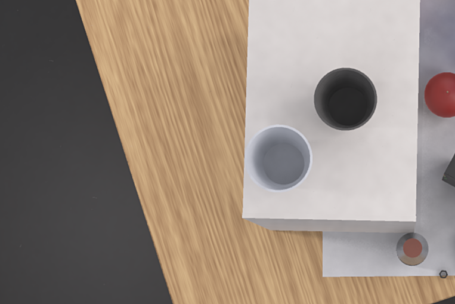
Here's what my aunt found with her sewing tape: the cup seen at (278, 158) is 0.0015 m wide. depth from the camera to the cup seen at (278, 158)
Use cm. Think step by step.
0.0015 m can't be right, so I'll go by the picture.
Physical span ≈ 9.4 cm
Opposite edges: (244, 158), (312, 158)
Apparent span = 312 - 244 = 68 px
Focal length ≈ 1670 px
Depth = focal length × physical span / apparent span = 1670 × 9.4 / 68 = 230.9 cm
